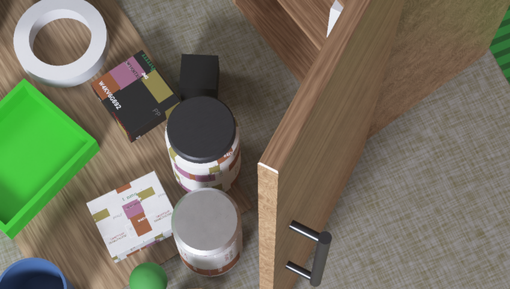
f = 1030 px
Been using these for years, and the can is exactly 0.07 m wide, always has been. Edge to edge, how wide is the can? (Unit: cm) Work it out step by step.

True span ≈ 7.0 cm (as stated)
So the width is 7.0 cm.
